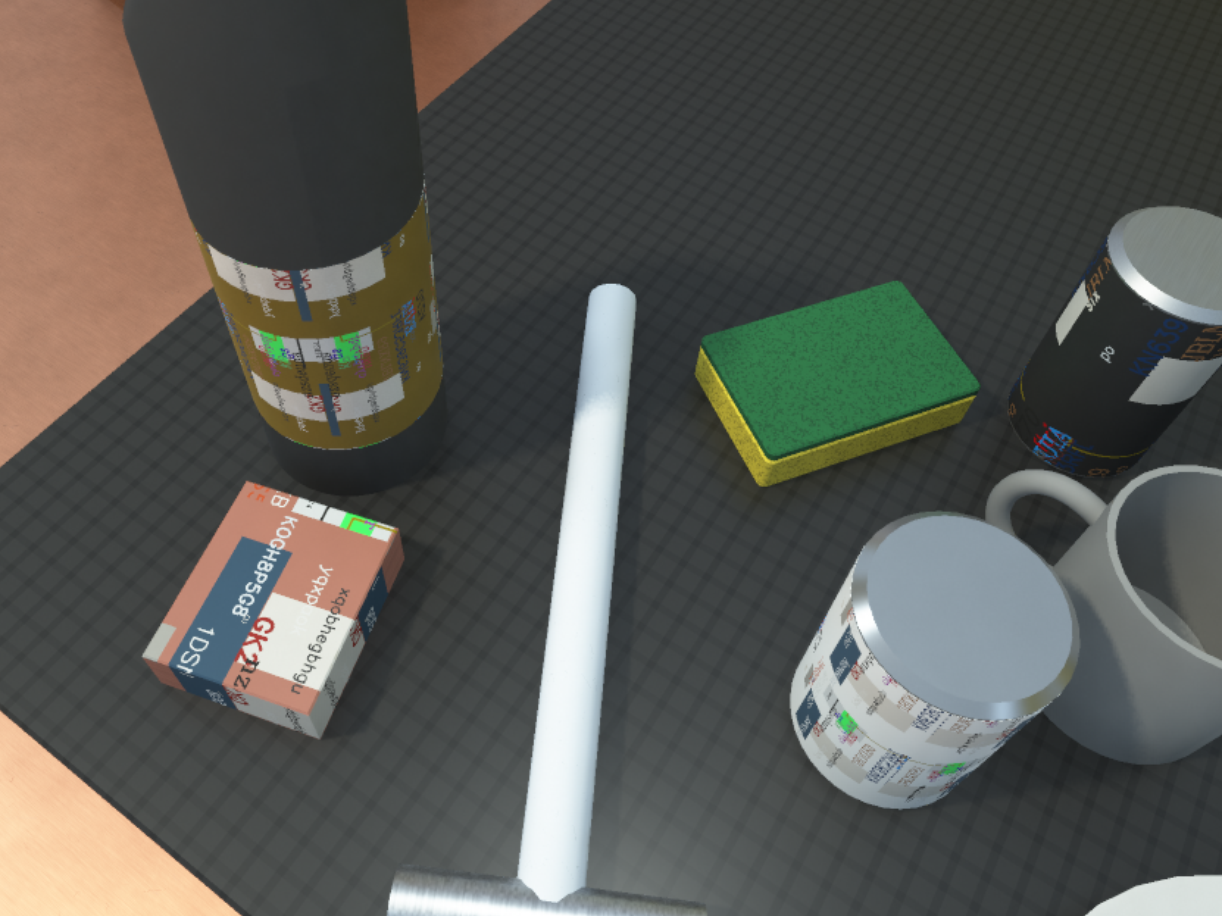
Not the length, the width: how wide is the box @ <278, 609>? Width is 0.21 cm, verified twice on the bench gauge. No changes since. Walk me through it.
0.21 cm can't be right, so I'll go by the picture.
Depth ≈ 43.3 cm
Opposite edges: (196, 566), (364, 645)
Size in pixels = √((364 − 196)² + (645 − 566)²) = 186 px
Focal length ≈ 1050 px
Physical size = depth × size in pixels / focal length = 43.3 × 186 / 1050 = 7.7 cm
